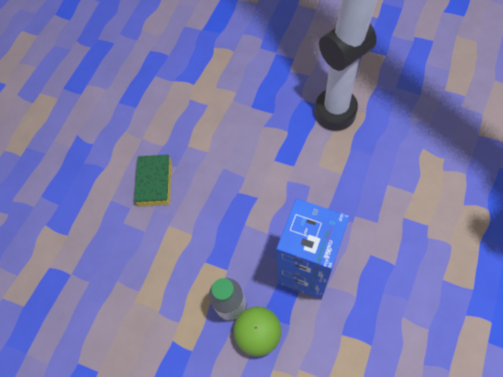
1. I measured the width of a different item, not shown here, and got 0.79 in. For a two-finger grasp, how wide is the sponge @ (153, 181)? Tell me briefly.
That'd be about 2.4 in.
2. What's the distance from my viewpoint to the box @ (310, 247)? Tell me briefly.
Close to 24.5 in.
